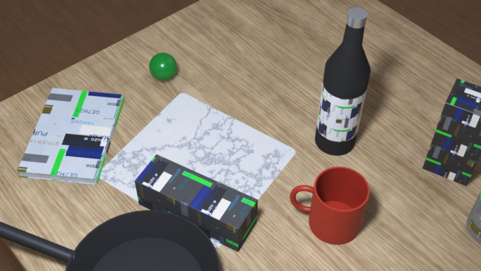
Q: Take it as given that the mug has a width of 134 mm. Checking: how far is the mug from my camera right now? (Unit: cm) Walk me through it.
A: Actual span = 13.4 cm (given)
Endpoints: (309, 224), (367, 182)
Apparent span = sqrt((367 - 309)^2 + (224 - 182)^2) = 72 px
Focal length: about 660 px
Depth = focal length * actual span / apparent span = 660 * 13.4 / 72 = 122.8 cm
